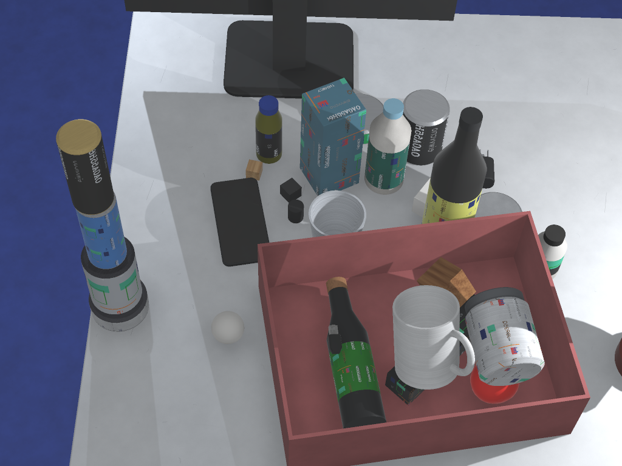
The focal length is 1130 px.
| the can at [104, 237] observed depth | 148 cm |
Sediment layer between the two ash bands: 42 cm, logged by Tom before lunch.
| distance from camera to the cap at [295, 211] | 175 cm |
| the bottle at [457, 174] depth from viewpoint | 157 cm |
